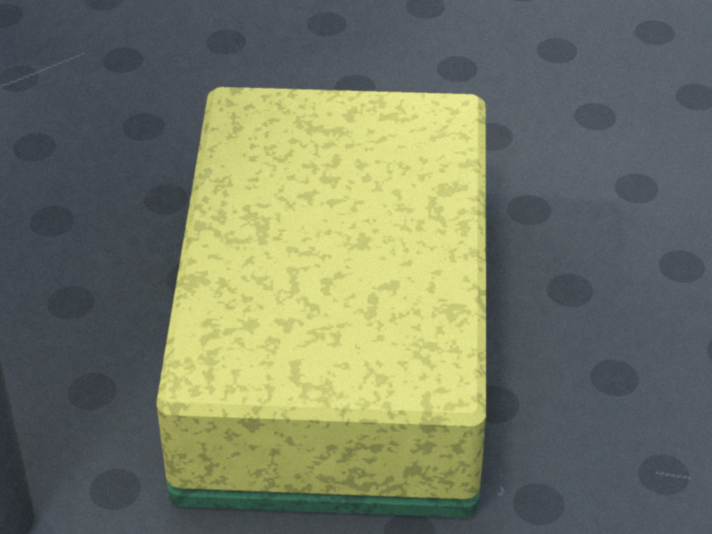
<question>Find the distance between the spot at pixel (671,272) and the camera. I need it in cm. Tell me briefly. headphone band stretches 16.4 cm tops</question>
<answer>Approximately 46.5 cm.</answer>
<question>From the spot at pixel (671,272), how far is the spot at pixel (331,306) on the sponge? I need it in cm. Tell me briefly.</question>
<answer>Close to 10.5 cm.</answer>
